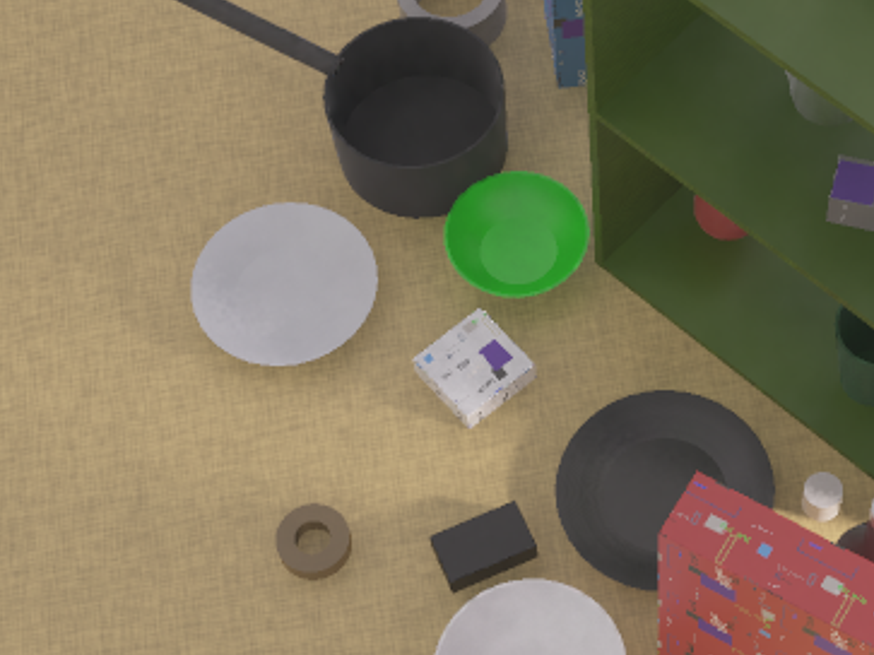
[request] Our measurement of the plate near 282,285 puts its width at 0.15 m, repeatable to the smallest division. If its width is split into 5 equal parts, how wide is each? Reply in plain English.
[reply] That comes to 0.03 m.
